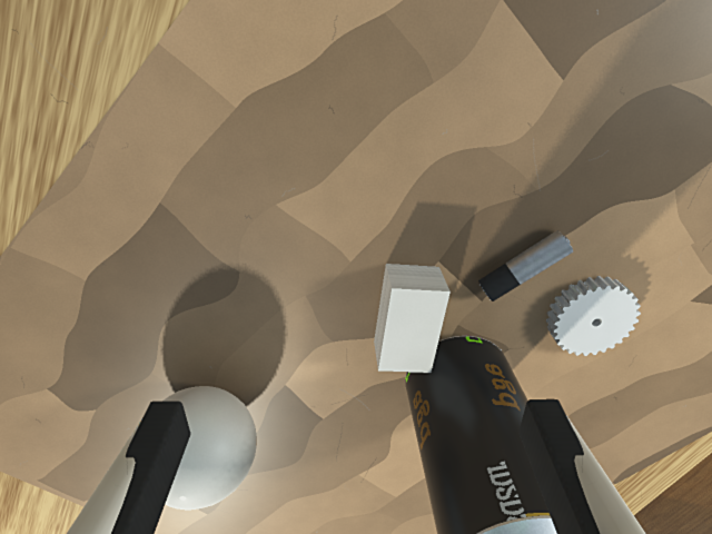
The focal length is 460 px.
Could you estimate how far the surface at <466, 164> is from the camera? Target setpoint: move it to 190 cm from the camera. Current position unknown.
22.8 cm
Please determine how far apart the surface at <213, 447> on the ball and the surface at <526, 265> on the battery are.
19.2 cm
